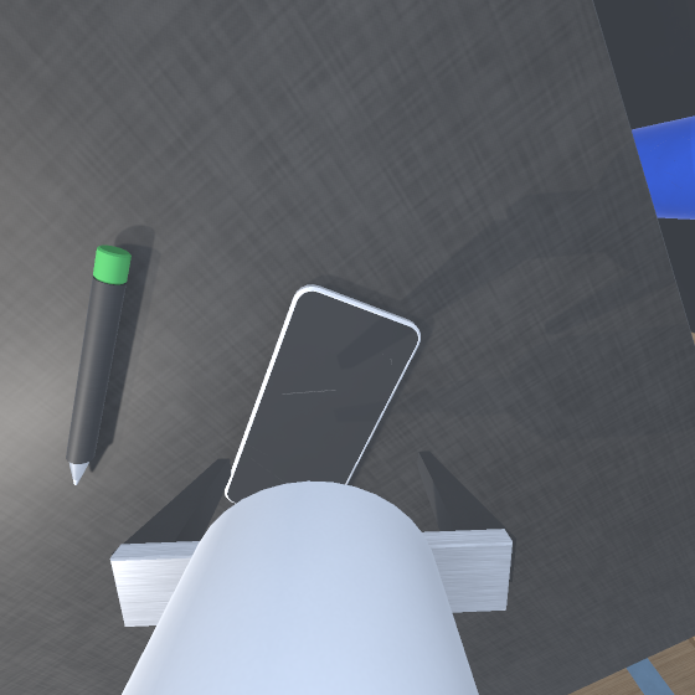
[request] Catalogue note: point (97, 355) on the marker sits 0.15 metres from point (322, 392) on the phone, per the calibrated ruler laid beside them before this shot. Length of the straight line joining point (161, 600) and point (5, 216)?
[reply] Taking depth into account, point (161, 600) and point (5, 216) are 0.229 metres apart.
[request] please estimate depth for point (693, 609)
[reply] Point (693, 609) is at a depth of 0.455 metres.
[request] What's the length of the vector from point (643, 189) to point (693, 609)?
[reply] Straight-line distance, point (643, 189) to point (693, 609): 0.564 metres.
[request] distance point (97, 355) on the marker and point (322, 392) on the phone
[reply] A straight line from point (97, 355) on the marker to point (322, 392) on the phone would be 0.15 metres long.
